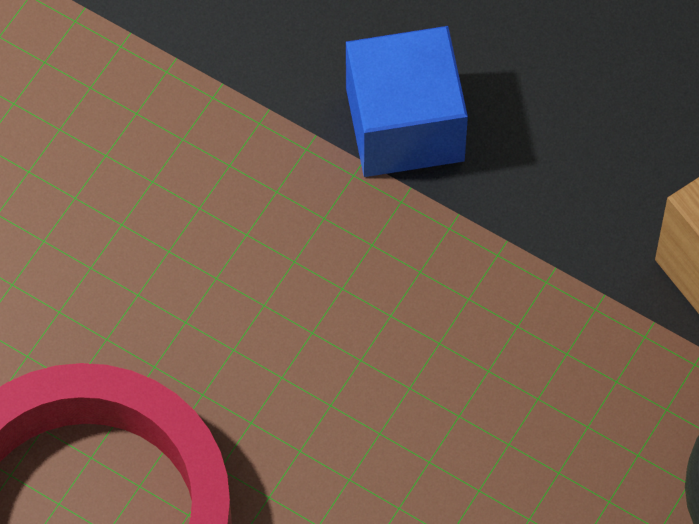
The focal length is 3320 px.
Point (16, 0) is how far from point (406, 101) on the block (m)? ~0.159 m
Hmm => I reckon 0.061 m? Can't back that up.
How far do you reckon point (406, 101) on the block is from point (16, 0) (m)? The distance is about 0.159 m.
